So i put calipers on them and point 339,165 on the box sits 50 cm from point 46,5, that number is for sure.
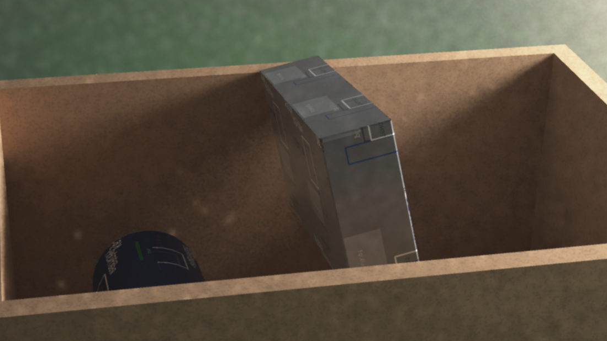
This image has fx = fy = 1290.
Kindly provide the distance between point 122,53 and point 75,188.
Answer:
30.7 cm
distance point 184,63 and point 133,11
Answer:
I get 5.4 cm.
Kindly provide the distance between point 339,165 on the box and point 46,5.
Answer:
No need to estimate: it's 50 cm.
